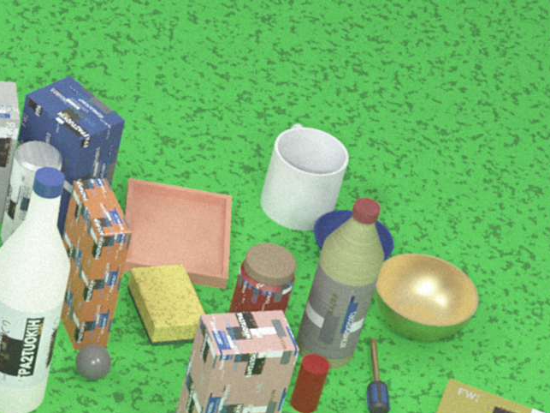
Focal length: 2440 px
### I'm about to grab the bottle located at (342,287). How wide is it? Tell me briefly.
Probably around 0.2 feet.

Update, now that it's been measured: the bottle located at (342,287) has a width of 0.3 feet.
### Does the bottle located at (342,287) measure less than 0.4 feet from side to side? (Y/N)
Y.

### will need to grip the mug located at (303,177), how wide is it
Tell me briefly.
0.4 feet

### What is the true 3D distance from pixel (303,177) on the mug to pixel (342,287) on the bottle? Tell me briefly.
1.1 feet

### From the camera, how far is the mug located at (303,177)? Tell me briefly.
That's 12.9 feet.

